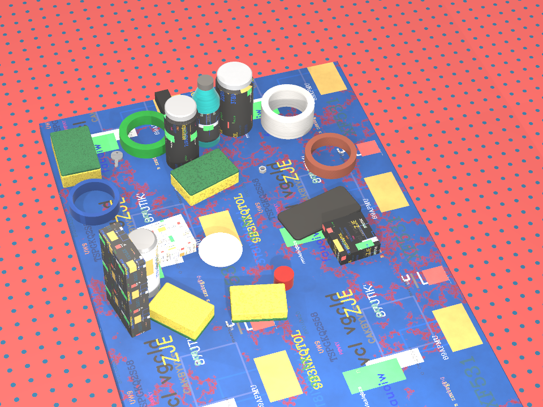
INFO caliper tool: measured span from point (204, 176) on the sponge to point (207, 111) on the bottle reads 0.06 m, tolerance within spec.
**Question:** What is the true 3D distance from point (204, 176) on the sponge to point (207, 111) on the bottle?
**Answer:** 0.06 m

